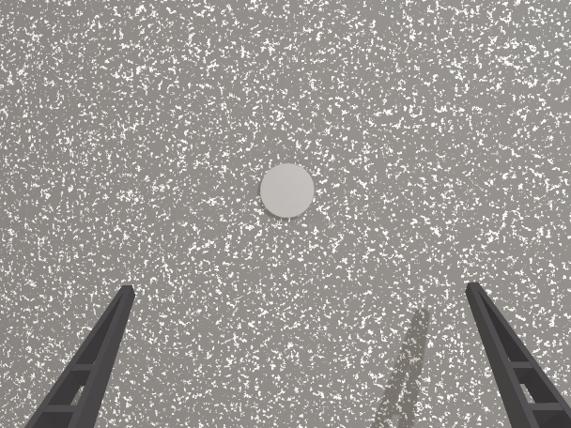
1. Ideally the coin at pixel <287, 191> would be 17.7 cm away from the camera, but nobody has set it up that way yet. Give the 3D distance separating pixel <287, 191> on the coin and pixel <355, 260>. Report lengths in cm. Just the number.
3.3
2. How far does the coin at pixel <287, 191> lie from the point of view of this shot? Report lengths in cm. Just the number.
15.5
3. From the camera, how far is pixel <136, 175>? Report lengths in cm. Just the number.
16.4
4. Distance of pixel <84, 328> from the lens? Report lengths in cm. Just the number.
16.6
